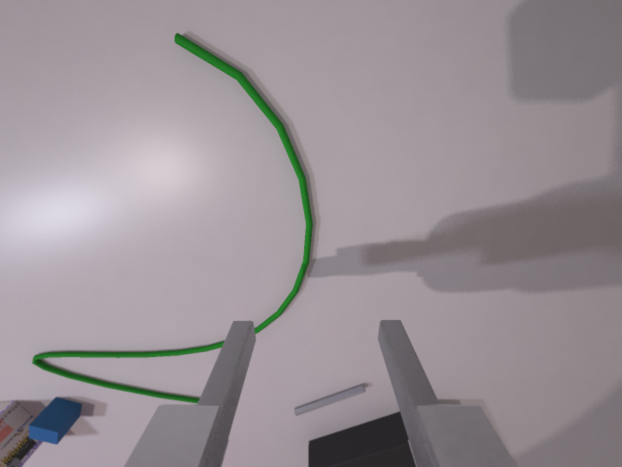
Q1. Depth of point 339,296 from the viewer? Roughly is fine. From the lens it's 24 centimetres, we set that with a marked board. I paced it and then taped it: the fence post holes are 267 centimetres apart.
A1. 24 centimetres

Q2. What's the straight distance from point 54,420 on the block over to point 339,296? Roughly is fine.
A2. around 41 centimetres

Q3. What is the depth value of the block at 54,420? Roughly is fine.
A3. around 30 centimetres

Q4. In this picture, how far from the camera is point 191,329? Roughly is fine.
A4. around 26 centimetres

